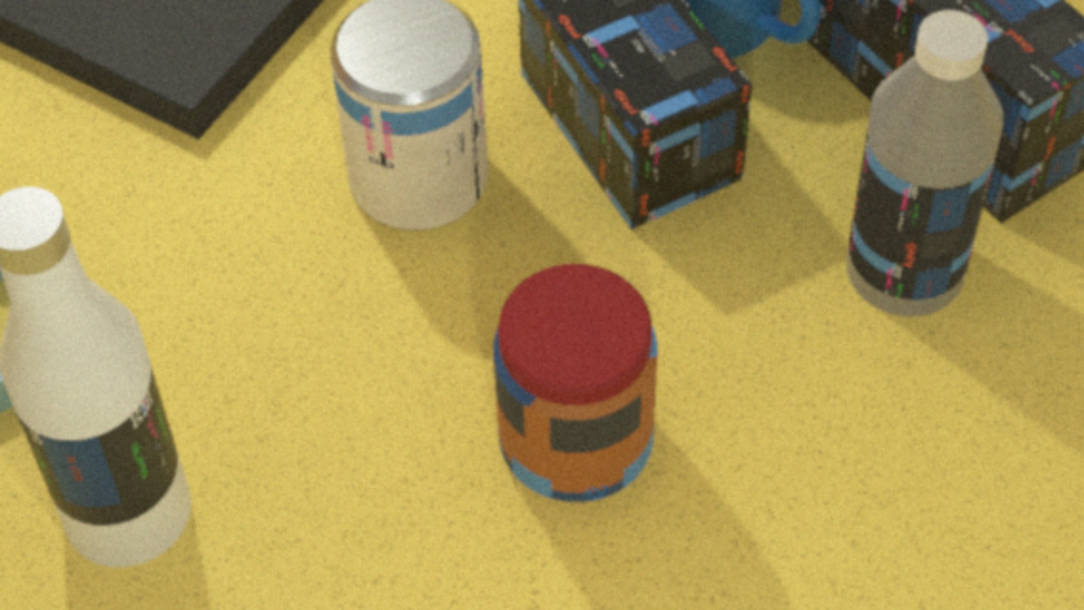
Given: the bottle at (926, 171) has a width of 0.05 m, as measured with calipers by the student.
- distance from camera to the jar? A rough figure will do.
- approx. 0.76 m
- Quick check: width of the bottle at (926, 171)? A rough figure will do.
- 0.05 m
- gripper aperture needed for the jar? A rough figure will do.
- approx. 0.06 m
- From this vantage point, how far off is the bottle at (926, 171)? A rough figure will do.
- approx. 0.8 m
